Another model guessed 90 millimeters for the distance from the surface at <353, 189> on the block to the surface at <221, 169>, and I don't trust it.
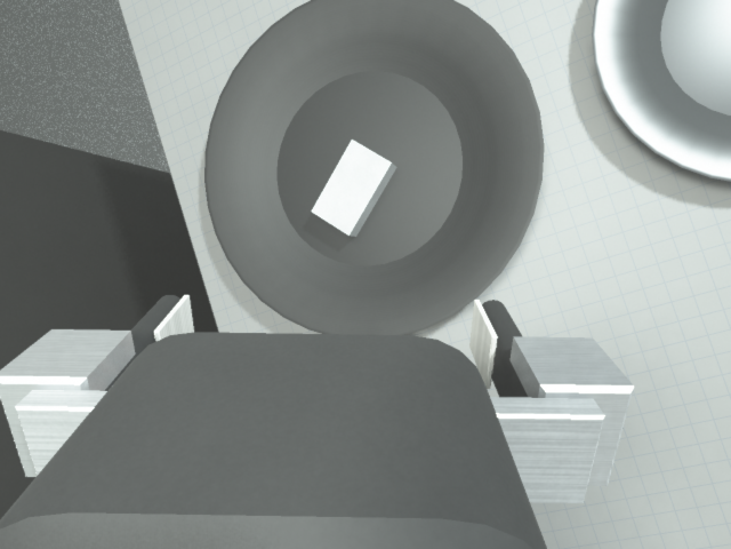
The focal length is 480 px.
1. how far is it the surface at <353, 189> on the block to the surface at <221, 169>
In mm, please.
It's about 120 millimeters.
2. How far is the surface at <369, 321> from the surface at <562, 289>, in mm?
They're about 146 millimeters apart.
